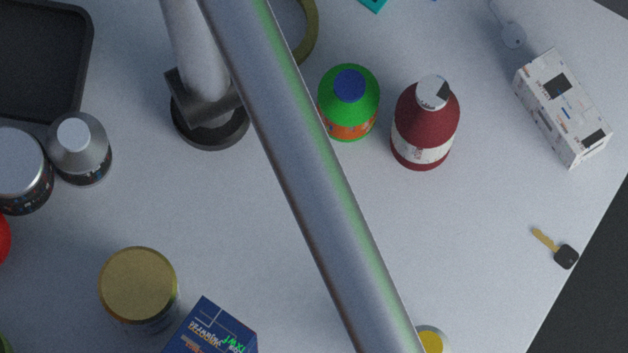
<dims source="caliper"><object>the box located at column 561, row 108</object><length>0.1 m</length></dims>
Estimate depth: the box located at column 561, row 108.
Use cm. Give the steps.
True size: about 10.0 cm (given)
Endpoints: (529, 62), (592, 154)
Size in pixels = sqrt((592 - 529)^2 + (154 - 62)^2) = 112 px
Focal length: about 2740 px
Distance from the camera = focal length * true size / size in pixels = 2740 * 10.0 / 112 = 244.6 cm
